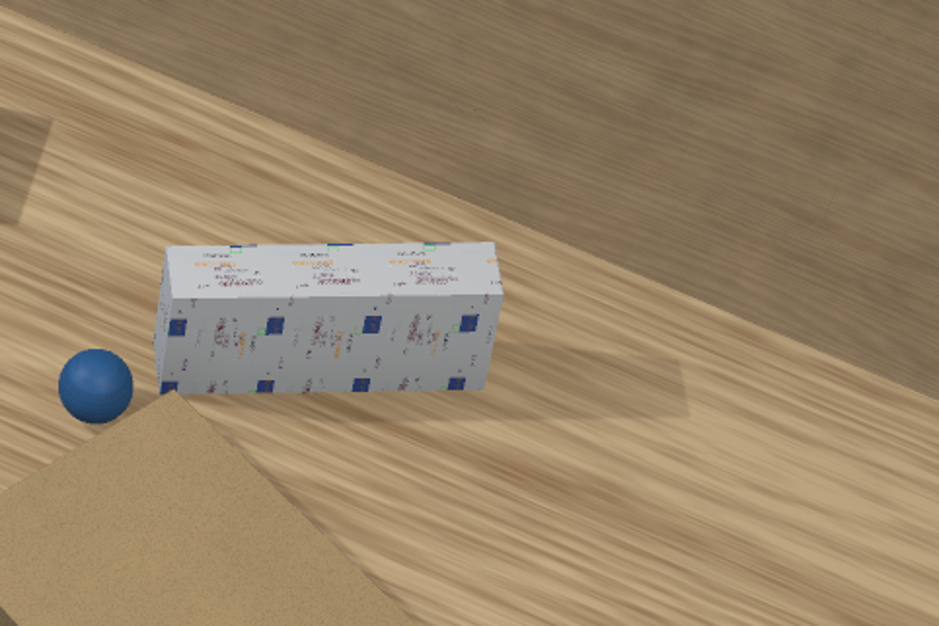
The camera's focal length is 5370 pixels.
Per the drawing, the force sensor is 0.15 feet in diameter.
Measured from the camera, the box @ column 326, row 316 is 9.2 feet away.
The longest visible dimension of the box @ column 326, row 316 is 0.6 feet.
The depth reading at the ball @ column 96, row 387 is 9.2 feet.
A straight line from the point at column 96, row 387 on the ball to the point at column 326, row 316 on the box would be 0.4 feet long.
